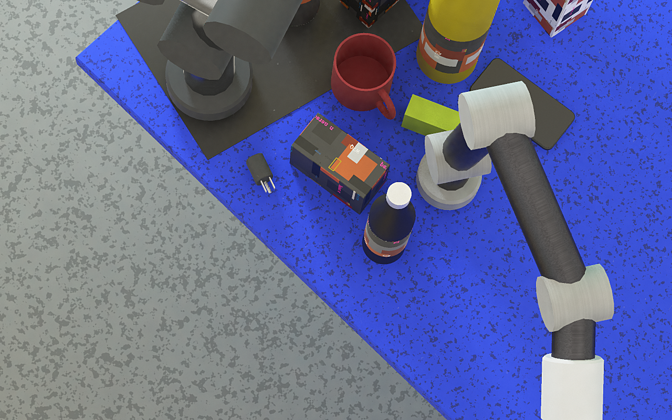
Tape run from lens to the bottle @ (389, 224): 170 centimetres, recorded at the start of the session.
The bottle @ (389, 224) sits 170 centimetres from the camera.
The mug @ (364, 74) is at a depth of 189 centimetres.
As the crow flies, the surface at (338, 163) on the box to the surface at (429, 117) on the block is 13 centimetres.
